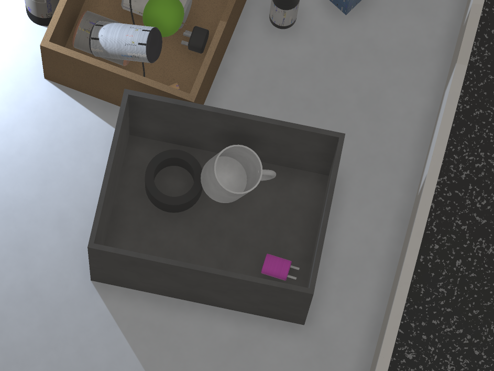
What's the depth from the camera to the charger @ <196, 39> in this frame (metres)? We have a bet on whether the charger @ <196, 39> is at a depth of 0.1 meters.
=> about 3.89 meters
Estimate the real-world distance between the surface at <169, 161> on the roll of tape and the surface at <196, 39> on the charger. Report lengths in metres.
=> about 0.24 meters
